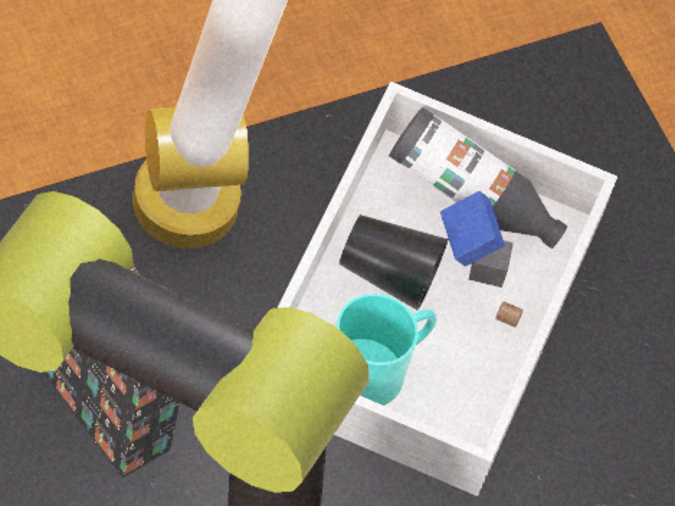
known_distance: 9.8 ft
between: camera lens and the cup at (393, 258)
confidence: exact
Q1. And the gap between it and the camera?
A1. 9.8 ft

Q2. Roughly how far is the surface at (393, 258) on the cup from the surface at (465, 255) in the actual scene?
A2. 0.2 ft

